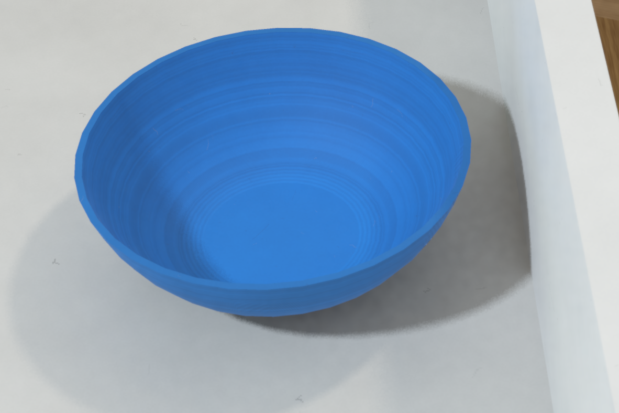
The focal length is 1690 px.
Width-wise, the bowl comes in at 153 millimeters.
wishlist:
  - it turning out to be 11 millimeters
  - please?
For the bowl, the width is 153 millimeters.
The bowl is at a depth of 727 millimeters.
